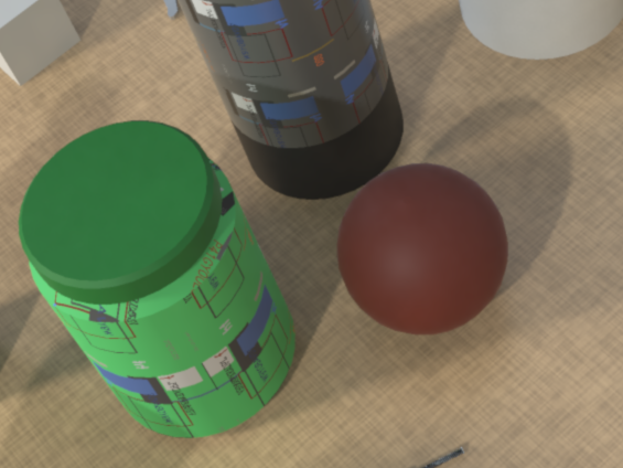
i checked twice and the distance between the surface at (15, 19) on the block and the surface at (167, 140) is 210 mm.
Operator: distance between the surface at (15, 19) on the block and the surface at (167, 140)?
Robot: 210 mm
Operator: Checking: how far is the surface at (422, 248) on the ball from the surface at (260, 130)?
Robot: ~106 mm
